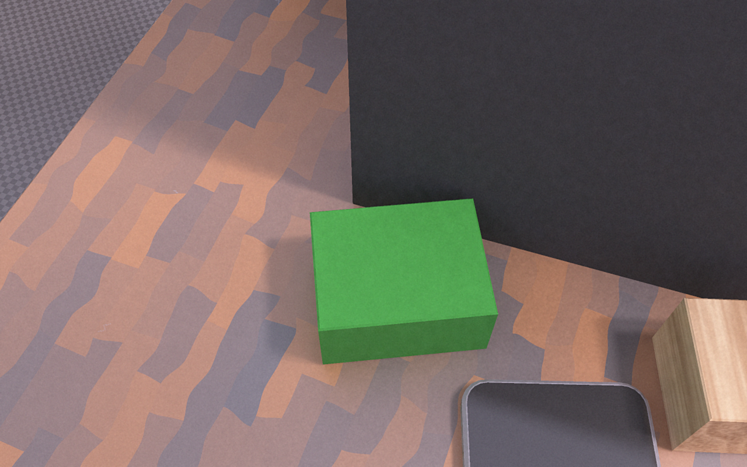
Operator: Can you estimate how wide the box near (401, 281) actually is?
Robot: 2.7 inches.
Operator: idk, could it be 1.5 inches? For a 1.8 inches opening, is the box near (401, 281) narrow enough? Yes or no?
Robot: No.
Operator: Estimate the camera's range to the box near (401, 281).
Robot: 11.4 inches.
